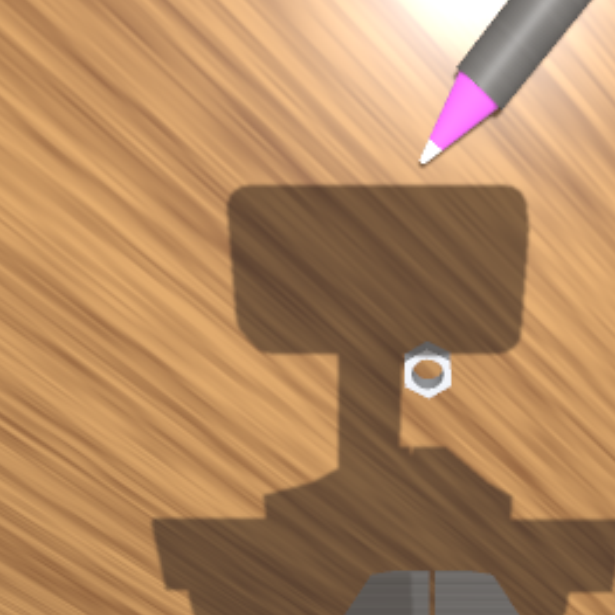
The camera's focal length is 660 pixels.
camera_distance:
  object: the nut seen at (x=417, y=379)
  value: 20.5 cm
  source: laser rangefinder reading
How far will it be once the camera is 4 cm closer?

16.5 cm

